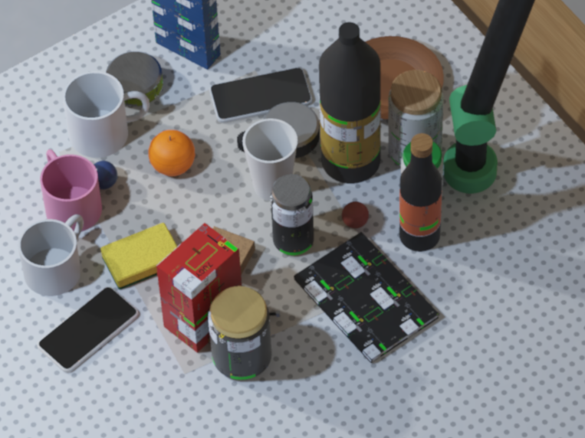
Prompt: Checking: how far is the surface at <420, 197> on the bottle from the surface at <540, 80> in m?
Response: The distance is about 0.41 m.

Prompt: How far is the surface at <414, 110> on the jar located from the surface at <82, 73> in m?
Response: That's roughly 0.5 m.

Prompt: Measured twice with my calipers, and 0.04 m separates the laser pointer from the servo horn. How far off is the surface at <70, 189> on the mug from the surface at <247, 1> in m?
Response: Somewhere around 0.44 m.

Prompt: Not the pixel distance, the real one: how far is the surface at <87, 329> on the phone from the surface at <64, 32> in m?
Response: I get 1.32 m.

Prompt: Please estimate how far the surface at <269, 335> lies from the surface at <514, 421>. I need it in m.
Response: Roughly 0.36 m in a straight line.

